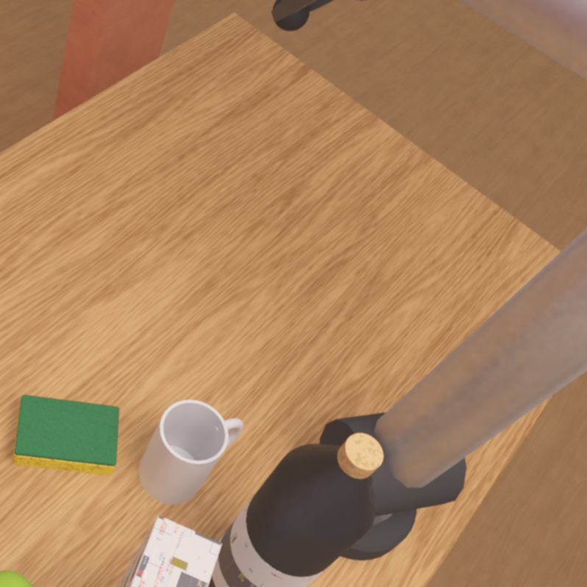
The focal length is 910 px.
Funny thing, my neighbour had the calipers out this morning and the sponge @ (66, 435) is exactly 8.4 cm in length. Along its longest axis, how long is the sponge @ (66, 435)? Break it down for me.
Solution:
True span = 8.4 cm (your figure)
No estimate is needed, so the answer is 8.4 cm.
